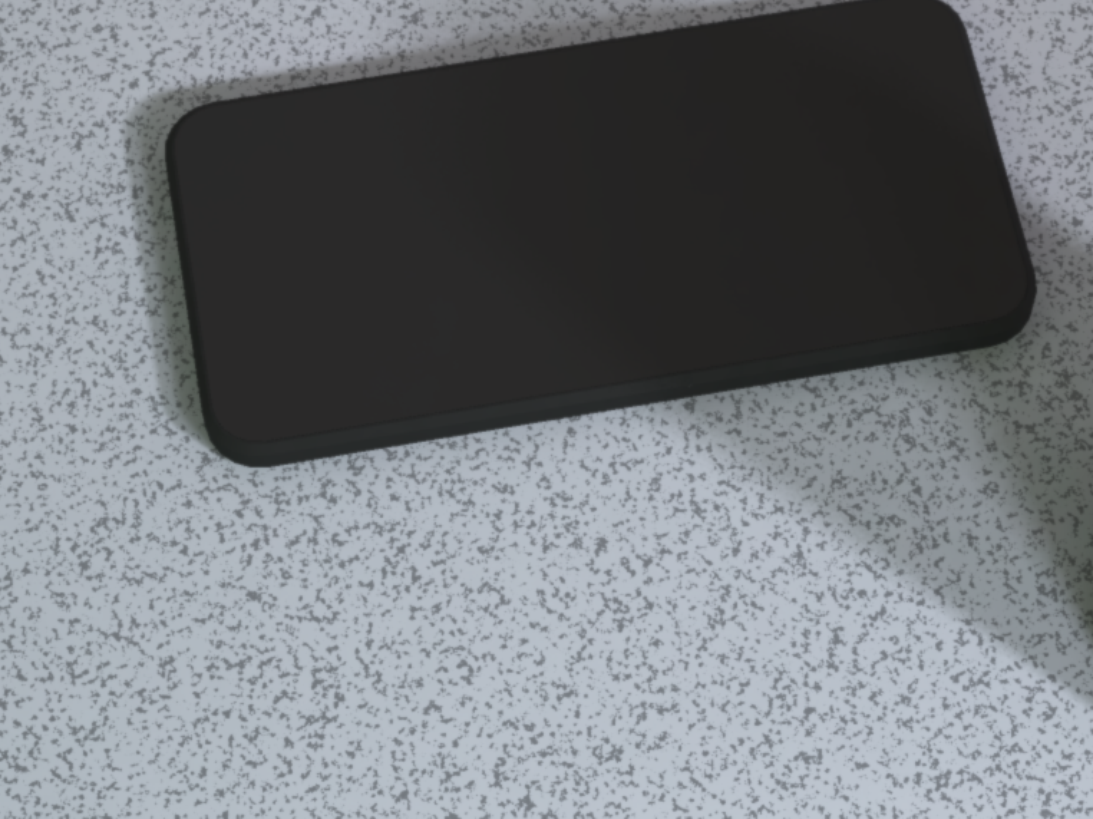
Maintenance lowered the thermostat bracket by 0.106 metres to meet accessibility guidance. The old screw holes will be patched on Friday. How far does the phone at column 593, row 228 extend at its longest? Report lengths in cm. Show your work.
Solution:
Depth: about 58.8 cm
Edges: (185, 294), (1001, 158)
Apparent size = sqrt((1001 - 185)^2 + (294 - 158)^2) = 827 px
Focal length: about 3330 px
Actual size = depth * apparent size / focal length = 58.8 * 827 / 3330 = 14.6 cm
